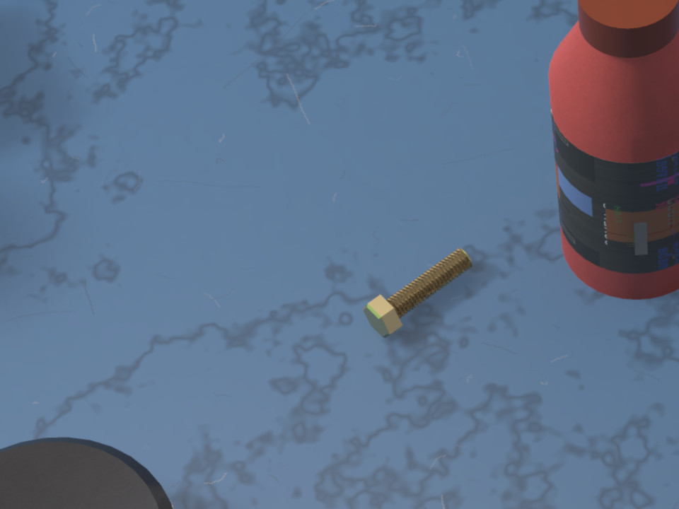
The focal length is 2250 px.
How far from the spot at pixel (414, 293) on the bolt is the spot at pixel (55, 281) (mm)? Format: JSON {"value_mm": 127}
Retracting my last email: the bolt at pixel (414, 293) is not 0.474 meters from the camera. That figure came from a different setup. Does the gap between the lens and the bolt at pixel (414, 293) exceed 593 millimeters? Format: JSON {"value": true}
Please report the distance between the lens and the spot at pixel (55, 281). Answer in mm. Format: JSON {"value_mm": 771}
